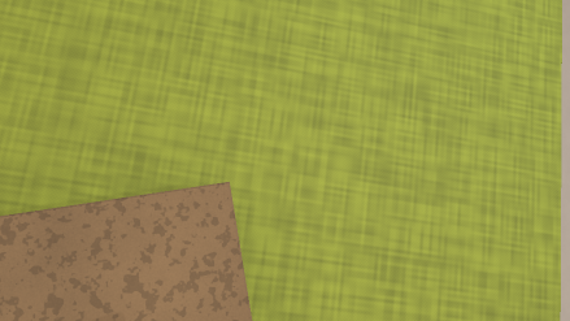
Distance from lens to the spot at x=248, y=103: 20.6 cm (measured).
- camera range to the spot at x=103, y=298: 14.5 cm.
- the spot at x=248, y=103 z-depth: 20.6 cm.
